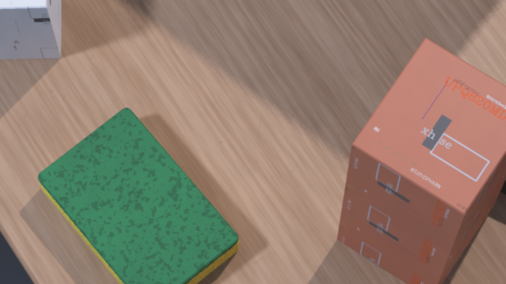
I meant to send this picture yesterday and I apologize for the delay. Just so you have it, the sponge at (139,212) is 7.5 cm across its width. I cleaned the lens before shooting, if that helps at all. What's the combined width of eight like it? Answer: 60 cm.
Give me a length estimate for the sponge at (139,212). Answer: 11.6 cm.
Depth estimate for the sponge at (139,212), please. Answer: 113.9 cm.
